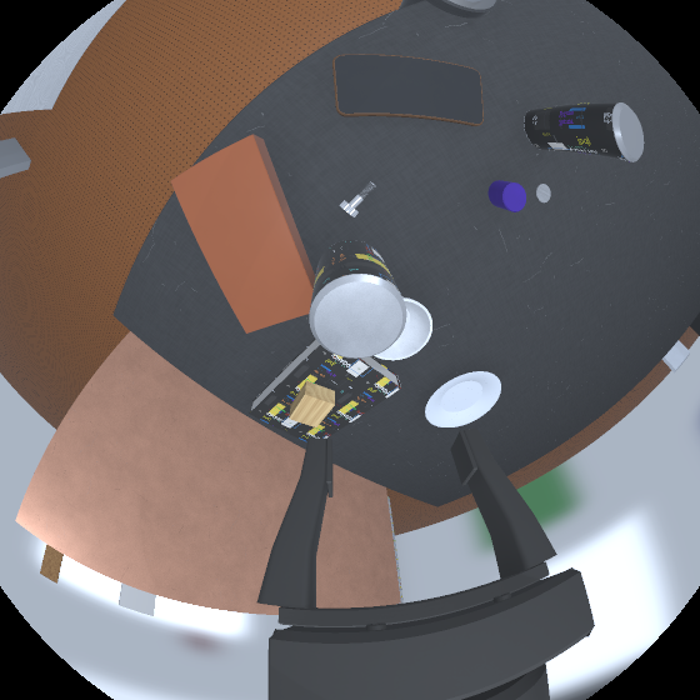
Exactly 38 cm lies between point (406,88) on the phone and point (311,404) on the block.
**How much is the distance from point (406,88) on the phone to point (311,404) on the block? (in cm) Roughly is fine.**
38

